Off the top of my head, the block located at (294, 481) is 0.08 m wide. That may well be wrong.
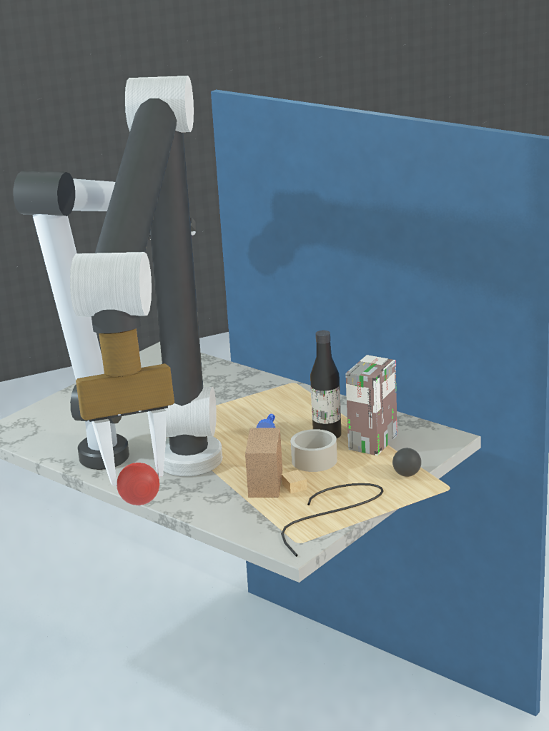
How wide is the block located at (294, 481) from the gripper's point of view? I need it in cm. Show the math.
Distance from the camera ~ 261.4 cm
Edge pixels: (282, 484), (305, 478)
Apparent size = sqrt((305 - 282)**2 + (484 - 478)**2) = 24 px
Focal length ~ 1350 px
Real size = distance from the camera * apparent size / focal length = 261.4 * 24 / 1350 = 4.6 cm
